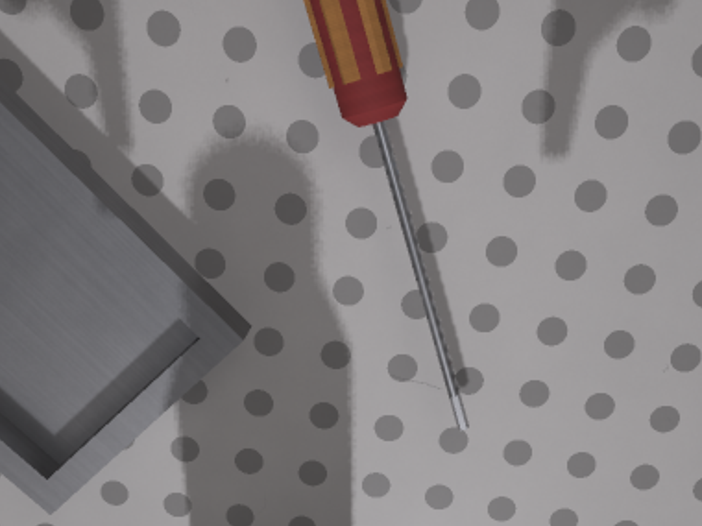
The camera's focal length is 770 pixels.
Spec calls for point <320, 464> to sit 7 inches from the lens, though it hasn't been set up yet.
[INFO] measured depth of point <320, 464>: 8.4 inches
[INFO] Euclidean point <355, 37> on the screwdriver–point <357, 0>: 0.3 inches
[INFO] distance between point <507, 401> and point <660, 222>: 2.4 inches
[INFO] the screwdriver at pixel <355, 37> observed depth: 6.7 inches
